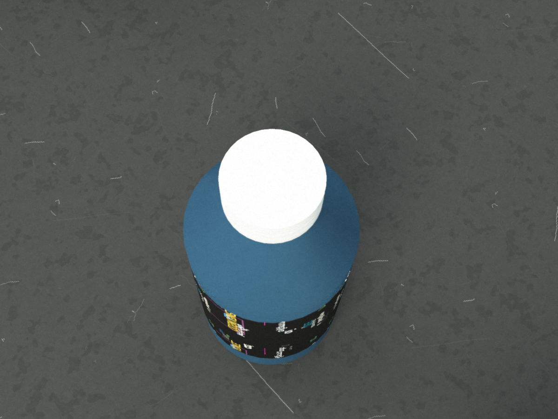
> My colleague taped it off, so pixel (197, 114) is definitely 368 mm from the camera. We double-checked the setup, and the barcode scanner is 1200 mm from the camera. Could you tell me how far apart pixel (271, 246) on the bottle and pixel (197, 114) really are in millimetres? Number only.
154
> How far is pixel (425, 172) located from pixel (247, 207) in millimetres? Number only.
164
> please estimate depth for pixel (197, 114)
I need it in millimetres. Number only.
368
